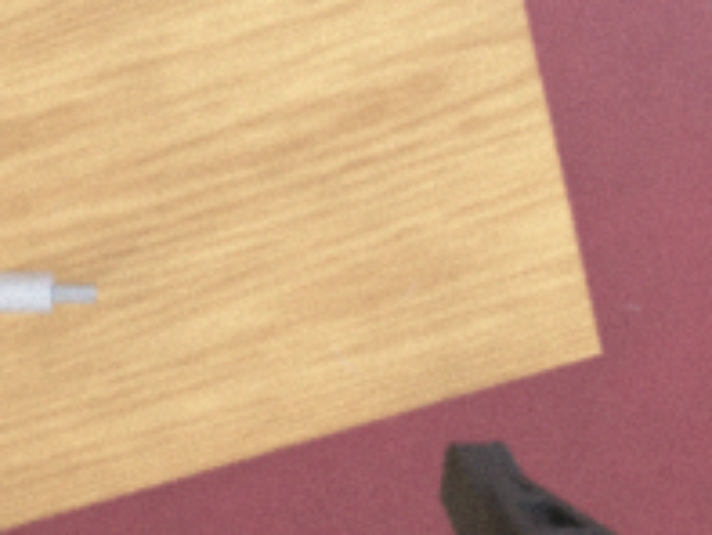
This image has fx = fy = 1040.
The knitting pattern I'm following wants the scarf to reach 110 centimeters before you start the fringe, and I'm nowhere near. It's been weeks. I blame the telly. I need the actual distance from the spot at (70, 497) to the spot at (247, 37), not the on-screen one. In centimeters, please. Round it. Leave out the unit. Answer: 13
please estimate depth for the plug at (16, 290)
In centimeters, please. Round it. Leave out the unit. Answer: 24
